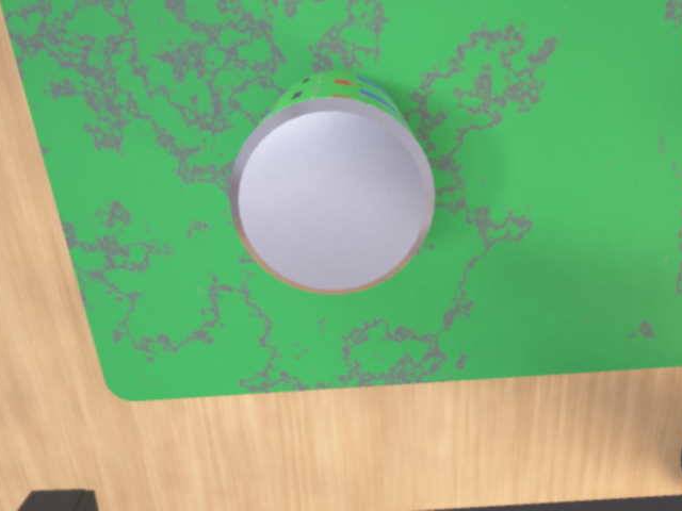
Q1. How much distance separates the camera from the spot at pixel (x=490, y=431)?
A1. About 379 millimetres

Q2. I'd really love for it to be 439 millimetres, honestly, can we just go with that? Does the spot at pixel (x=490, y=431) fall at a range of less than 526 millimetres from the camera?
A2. Yes

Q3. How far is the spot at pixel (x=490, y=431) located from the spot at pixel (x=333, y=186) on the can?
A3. About 253 millimetres

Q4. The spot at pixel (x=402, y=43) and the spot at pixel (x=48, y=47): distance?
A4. About 175 millimetres

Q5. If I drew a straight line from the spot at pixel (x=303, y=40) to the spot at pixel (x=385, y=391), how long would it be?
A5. About 217 millimetres

